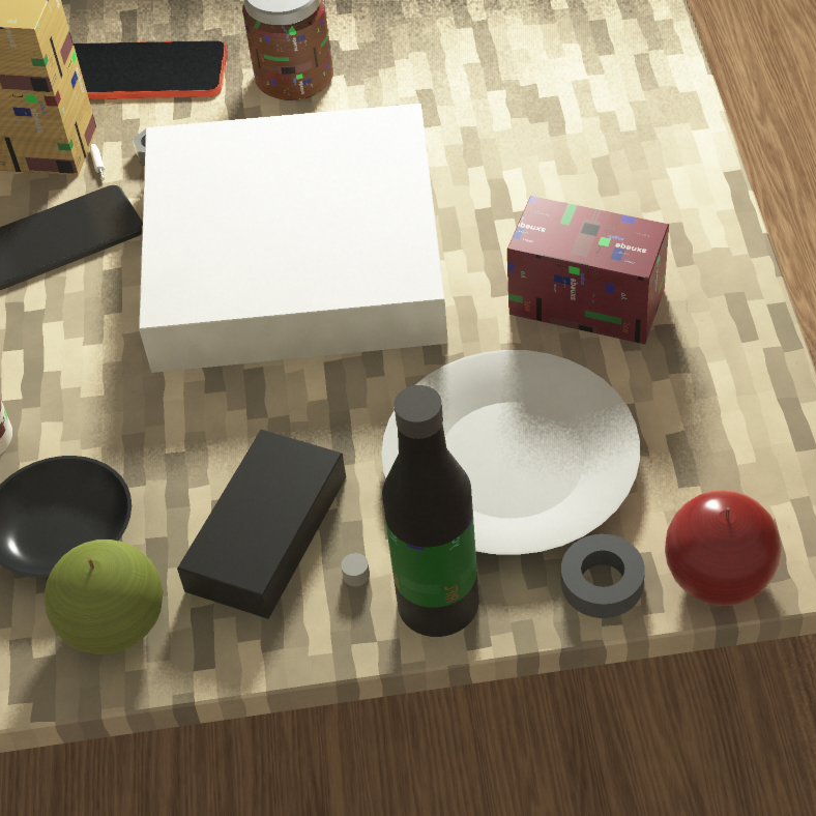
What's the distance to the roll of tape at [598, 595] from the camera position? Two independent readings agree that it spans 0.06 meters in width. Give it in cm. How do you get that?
True span ≈ 6.0 cm (your figure)
Endpoints: (561, 576), (643, 576)
Span in pixels = 643 - 561 = 82 px
Focal length ≈ 1680 px
Distance = focal length × true span / span in pixels = 1680 × 6.0 / 82 = 122.9 cm
